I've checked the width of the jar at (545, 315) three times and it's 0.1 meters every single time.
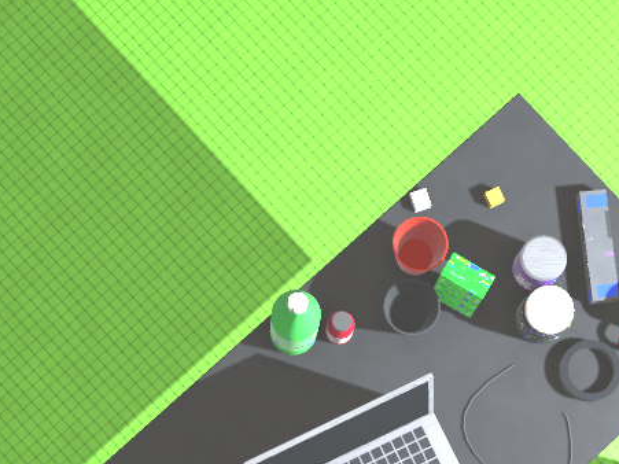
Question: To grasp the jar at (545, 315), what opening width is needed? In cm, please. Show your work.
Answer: Physical span = 10.0 cm (from the question)
There's nothing to calculate: the width is 10.0 cm.
